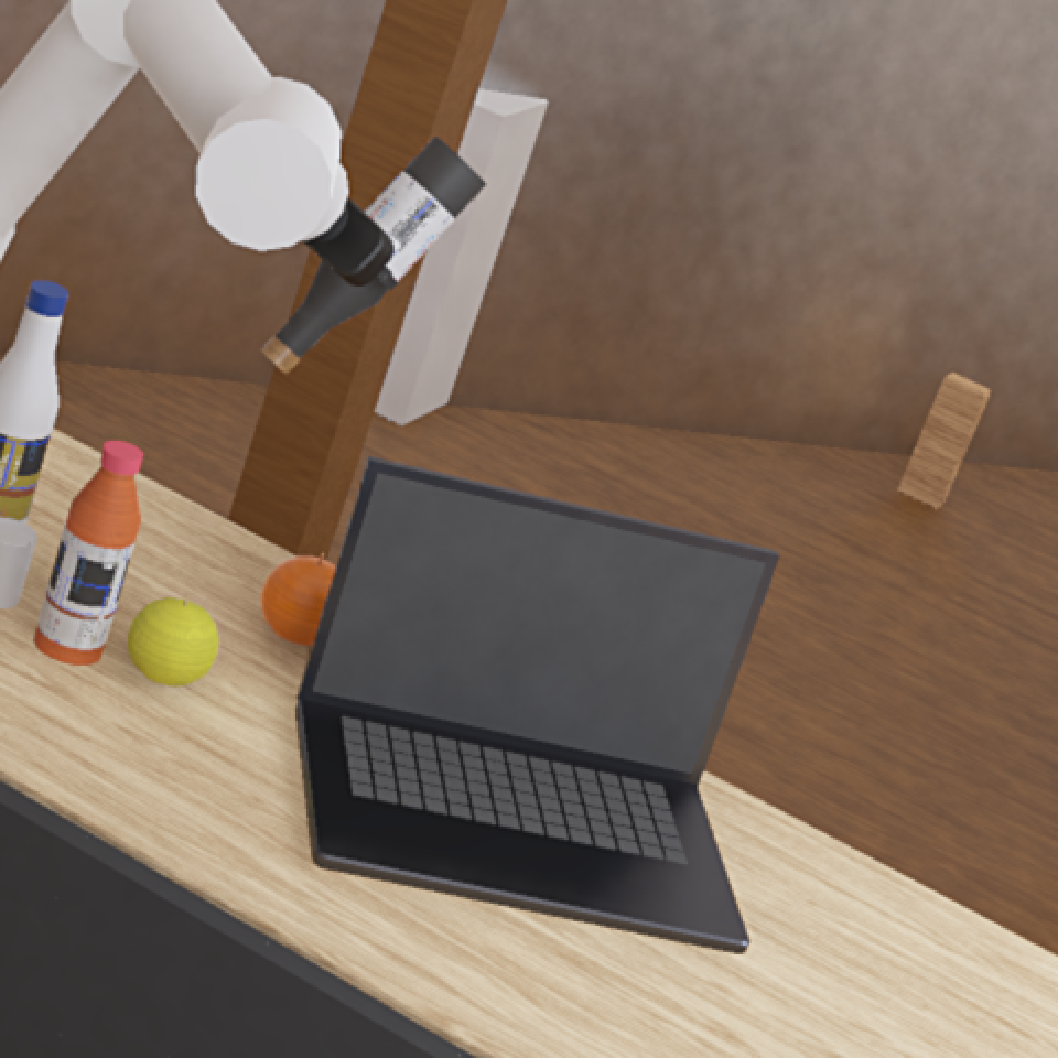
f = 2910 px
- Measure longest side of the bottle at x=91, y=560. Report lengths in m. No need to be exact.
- 0.2 m.
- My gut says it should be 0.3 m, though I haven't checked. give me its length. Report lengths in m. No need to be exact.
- 0.2 m.
